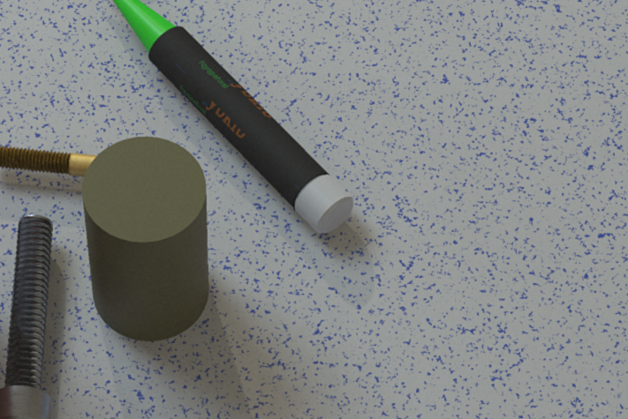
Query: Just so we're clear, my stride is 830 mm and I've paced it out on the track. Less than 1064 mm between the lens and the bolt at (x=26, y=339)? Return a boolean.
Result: True
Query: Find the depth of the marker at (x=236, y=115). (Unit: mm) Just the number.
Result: 871
